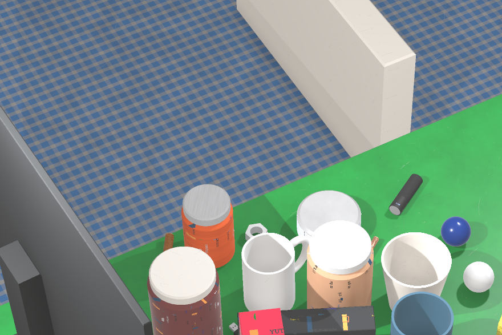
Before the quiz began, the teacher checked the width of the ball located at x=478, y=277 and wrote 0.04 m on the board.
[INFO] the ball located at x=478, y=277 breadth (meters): 0.04
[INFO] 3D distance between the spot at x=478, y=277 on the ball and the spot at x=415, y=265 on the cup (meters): 0.08
